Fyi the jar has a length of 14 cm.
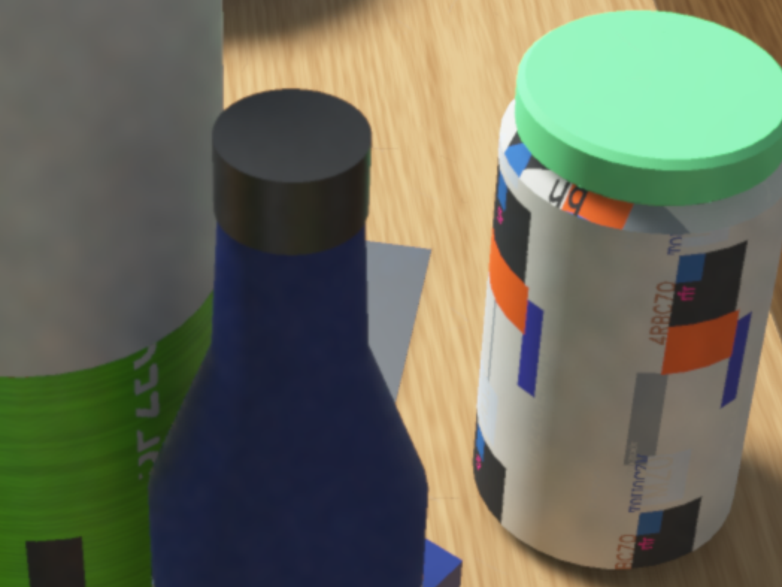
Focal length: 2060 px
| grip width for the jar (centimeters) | 6.6 |
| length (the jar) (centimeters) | 14 |
